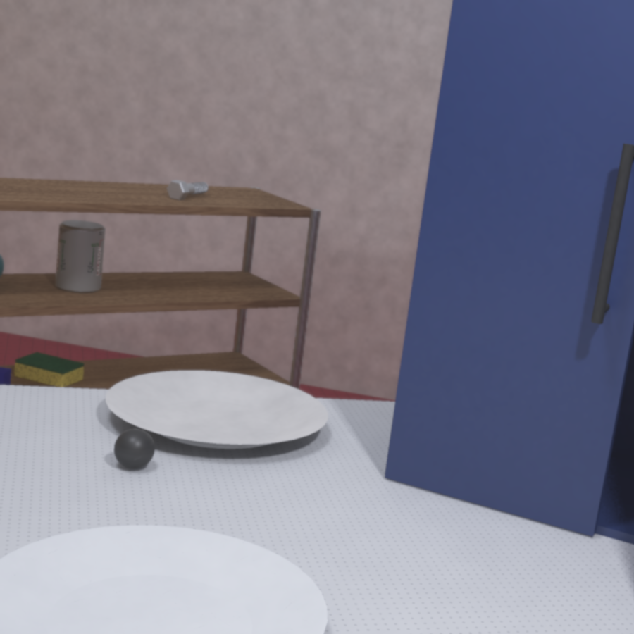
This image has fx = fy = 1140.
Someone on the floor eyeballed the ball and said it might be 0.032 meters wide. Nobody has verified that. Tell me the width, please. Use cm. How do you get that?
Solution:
Depth: about 112.4 cm
Endpoints: (114, 449), (154, 449)
Span in the image = 154 - 114 = 40 px
Real span = depth * span in the image / focal length = 112.4 * 40 / 1140 = 3.9 cm
